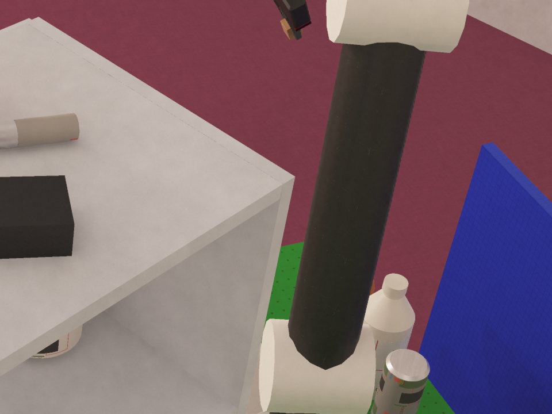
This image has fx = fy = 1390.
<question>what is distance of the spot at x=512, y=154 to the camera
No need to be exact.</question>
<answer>about 143 inches</answer>
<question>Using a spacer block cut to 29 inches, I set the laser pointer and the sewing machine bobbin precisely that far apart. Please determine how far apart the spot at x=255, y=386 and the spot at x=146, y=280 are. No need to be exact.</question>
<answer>about 36 inches</answer>
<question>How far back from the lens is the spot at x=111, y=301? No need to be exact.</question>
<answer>about 33 inches</answer>
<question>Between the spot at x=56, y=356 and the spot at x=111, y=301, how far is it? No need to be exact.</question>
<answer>about 11 inches</answer>
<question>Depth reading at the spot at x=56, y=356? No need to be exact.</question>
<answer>about 43 inches</answer>
